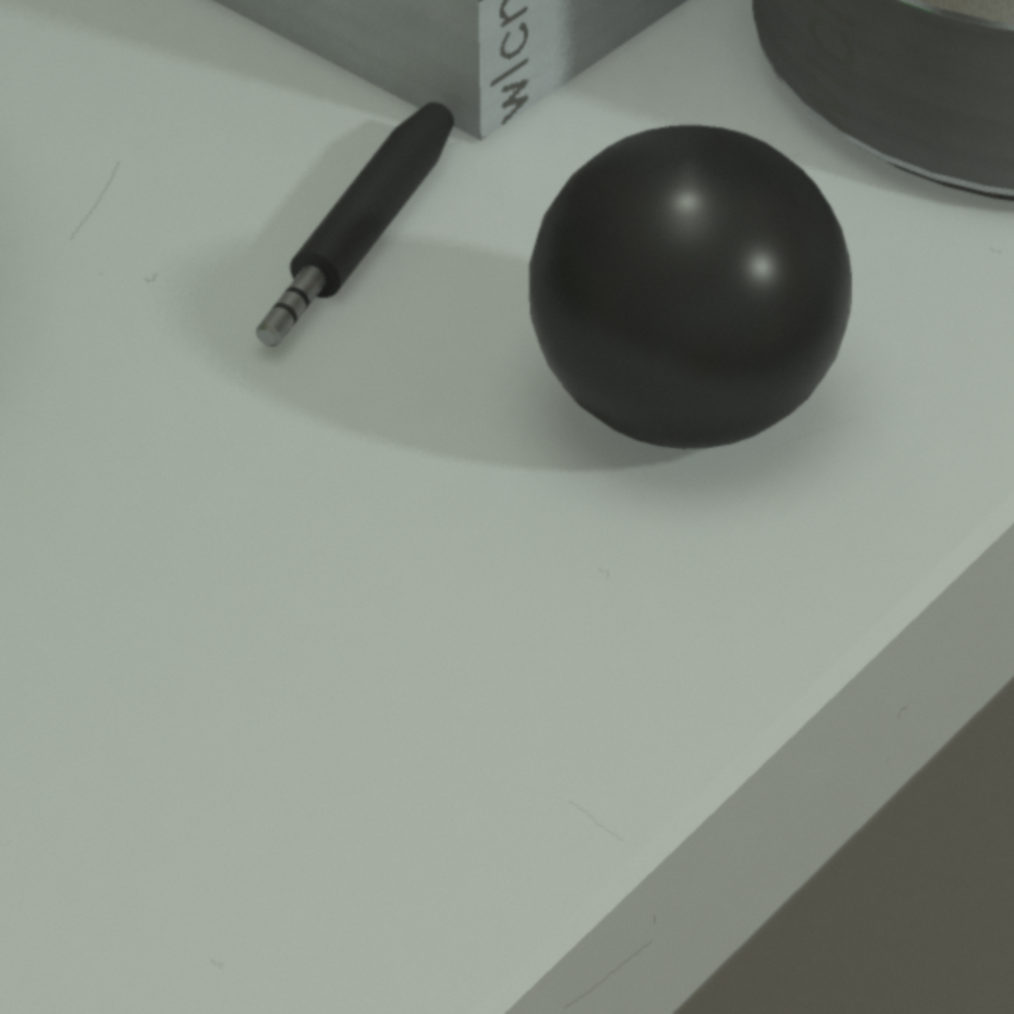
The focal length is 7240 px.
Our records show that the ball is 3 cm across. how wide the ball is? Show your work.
Physical span ≈ 3.0 cm, as given
Answer: 3.0 cm
